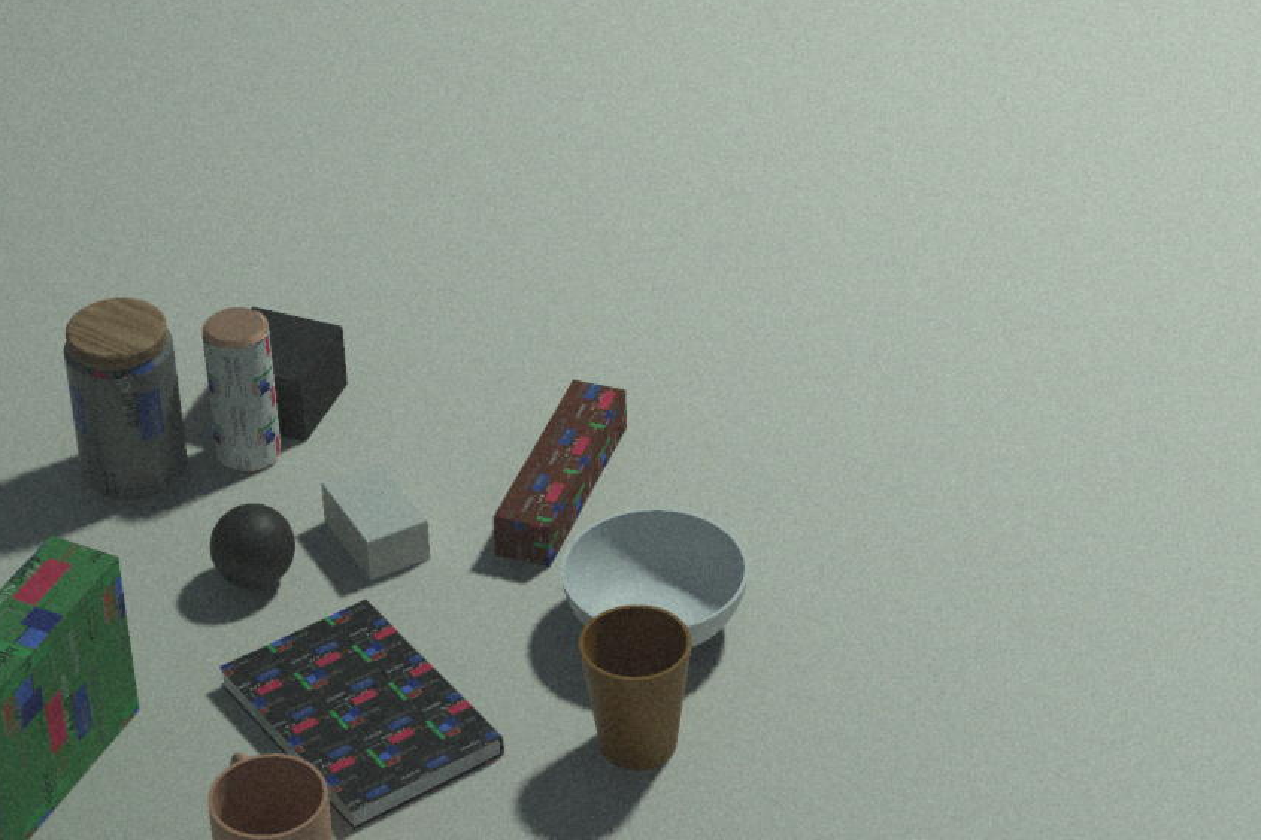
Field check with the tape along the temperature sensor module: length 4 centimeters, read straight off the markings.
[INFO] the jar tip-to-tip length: 16 centimeters
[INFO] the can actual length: 14 centimeters
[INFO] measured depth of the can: 288 centimeters
